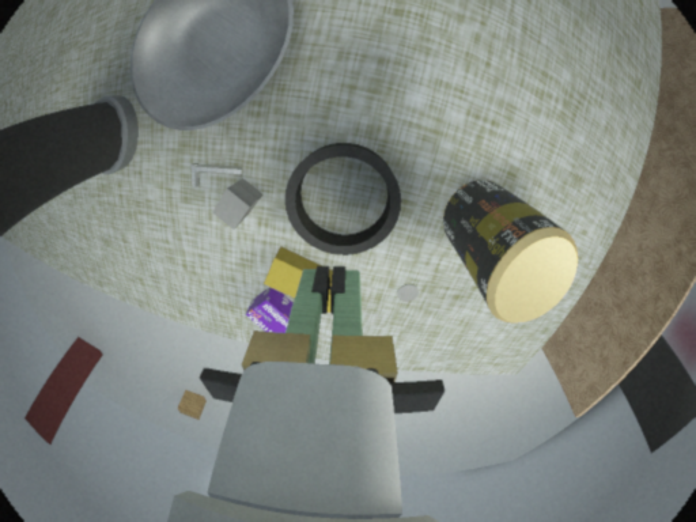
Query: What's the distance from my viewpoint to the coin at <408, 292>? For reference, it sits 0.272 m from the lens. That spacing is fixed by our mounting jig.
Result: 0.272 m.
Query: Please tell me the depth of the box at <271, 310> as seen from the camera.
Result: 0.258 m.
